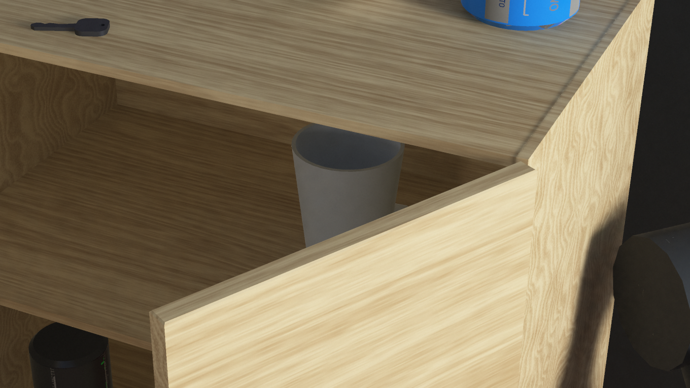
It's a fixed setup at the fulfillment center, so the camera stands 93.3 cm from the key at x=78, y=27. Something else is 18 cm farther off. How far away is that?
111.3 cm
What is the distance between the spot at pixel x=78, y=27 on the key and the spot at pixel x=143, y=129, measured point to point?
34.6 cm
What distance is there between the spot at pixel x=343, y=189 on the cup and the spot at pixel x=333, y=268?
29.2 cm
